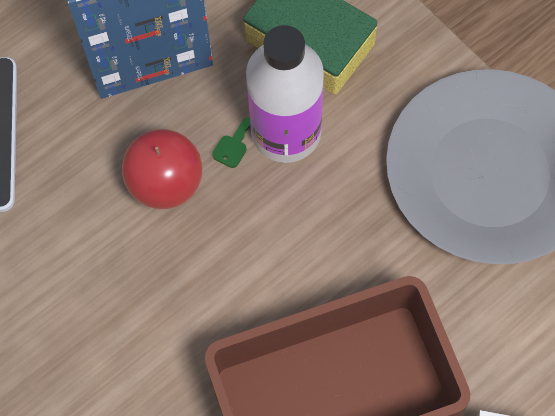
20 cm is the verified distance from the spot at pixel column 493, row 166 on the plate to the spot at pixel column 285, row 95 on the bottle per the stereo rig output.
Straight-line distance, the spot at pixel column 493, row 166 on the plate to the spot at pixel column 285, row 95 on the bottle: 20 cm.
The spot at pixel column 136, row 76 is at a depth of 98.1 cm.
